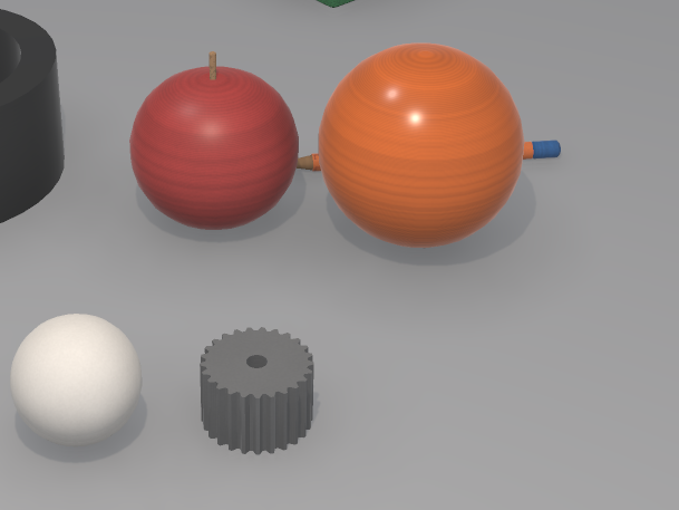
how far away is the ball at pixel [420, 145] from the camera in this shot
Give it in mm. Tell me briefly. Depth: 514 millimetres.
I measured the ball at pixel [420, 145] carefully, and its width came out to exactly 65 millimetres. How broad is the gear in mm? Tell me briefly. 31 millimetres wide.
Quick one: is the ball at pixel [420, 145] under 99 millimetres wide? Yes
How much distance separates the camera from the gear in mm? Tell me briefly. 421 millimetres from the camera.
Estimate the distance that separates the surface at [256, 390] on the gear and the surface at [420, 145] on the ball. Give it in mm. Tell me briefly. Straight line: 100 millimetres.
